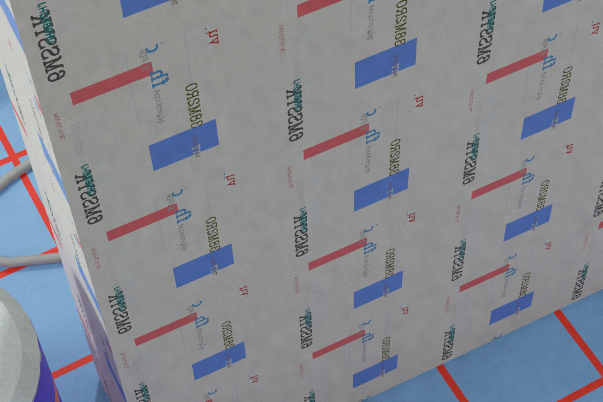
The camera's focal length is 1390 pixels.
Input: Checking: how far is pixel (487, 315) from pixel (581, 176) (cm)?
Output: approx. 6.9 centimeters
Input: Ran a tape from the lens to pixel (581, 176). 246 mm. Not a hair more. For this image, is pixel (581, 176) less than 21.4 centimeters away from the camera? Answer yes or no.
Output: no
